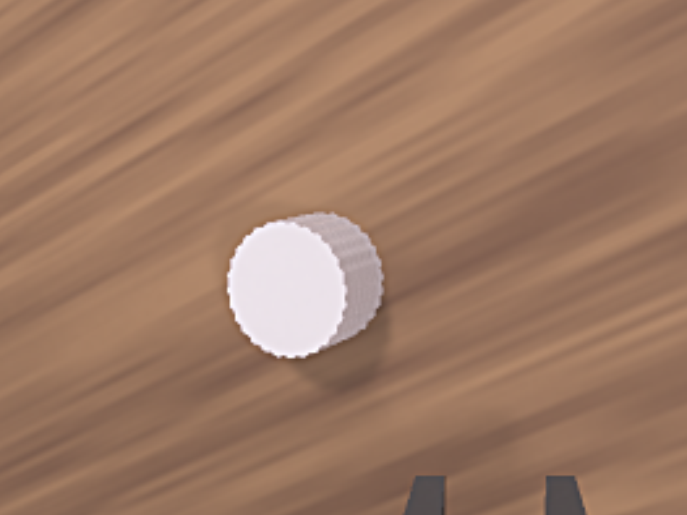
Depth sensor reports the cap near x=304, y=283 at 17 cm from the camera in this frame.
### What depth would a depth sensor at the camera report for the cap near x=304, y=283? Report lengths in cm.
No need to estimate: it's 17 cm.

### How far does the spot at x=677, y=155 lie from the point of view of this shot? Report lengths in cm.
That's 15.2 cm.

